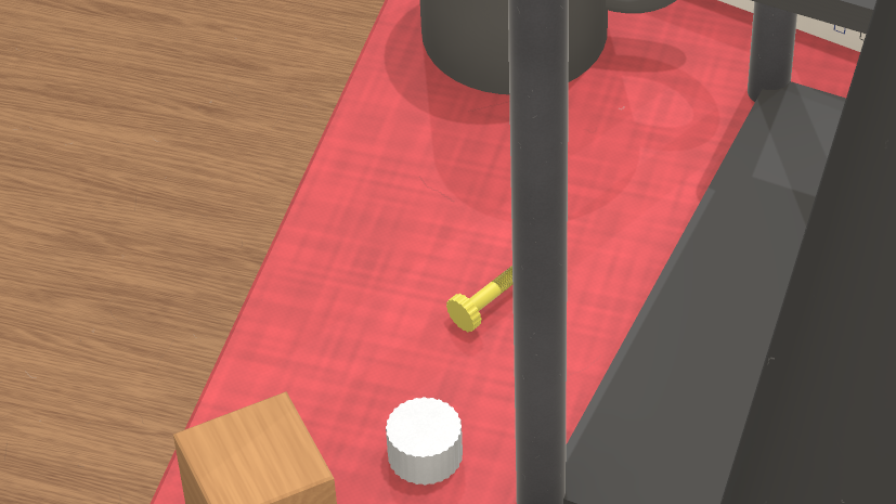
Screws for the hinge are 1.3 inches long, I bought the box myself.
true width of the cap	1 inch
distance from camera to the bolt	36.6 inches
